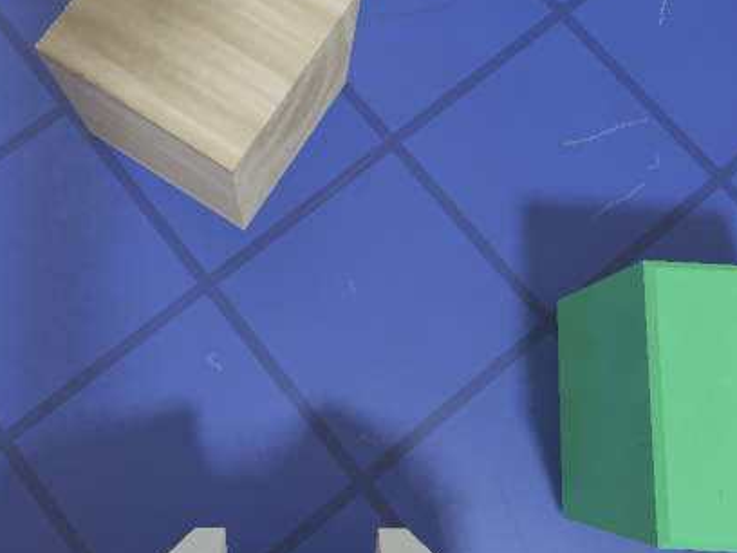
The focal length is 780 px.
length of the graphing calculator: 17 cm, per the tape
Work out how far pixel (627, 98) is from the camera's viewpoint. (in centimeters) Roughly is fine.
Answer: Close to 19 cm.
